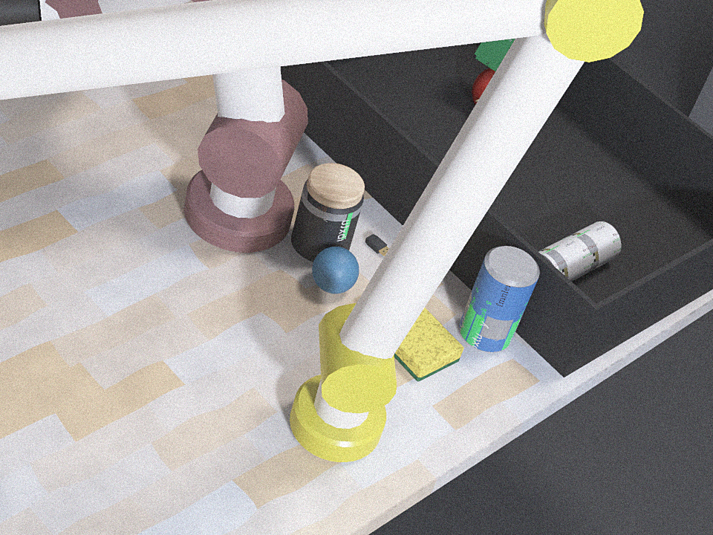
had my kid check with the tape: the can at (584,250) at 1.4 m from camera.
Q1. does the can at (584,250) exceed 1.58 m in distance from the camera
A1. No

